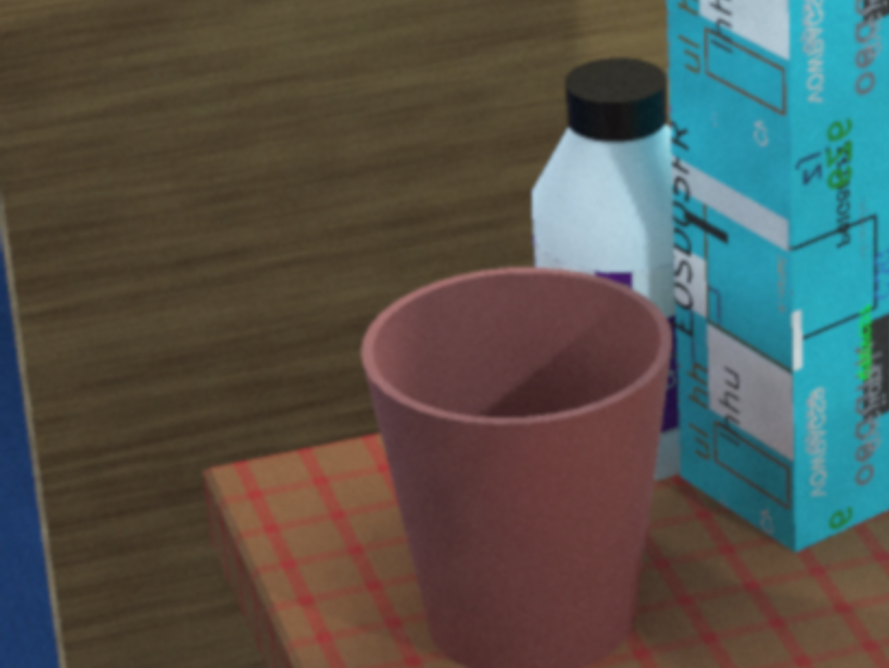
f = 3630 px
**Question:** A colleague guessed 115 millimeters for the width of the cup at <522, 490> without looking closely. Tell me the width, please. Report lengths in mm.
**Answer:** 73

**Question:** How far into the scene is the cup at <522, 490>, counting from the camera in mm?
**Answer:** 977

